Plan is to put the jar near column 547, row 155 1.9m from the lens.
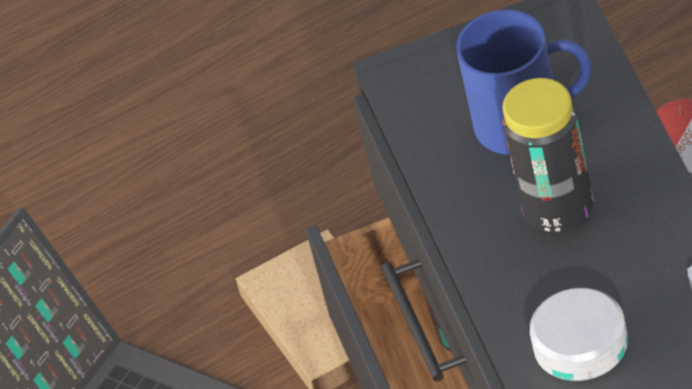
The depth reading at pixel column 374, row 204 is 4.67m.
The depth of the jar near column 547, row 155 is 3.87m.
